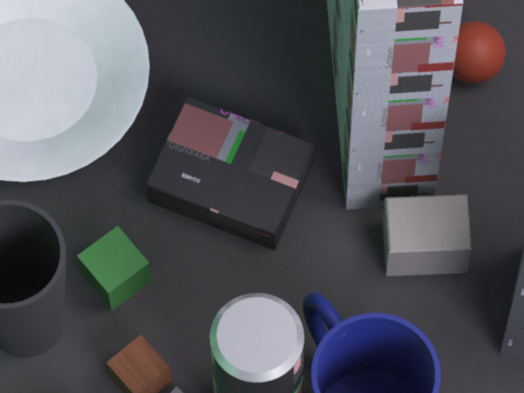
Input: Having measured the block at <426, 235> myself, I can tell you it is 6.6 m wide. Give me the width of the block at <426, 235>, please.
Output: I think there's been a mix-up: it looks like 0.05 m, not 6.6 m.
